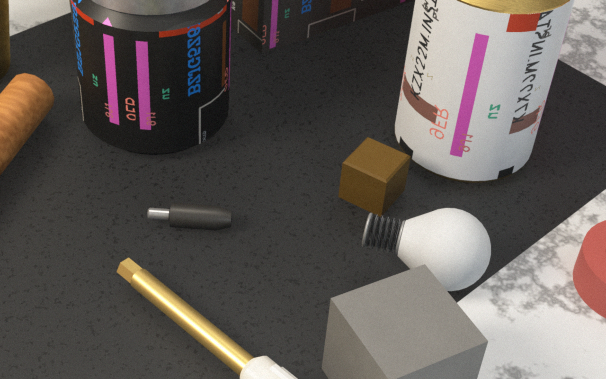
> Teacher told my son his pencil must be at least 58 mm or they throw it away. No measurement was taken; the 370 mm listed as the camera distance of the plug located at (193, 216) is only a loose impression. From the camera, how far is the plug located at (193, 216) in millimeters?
483 mm from the camera.
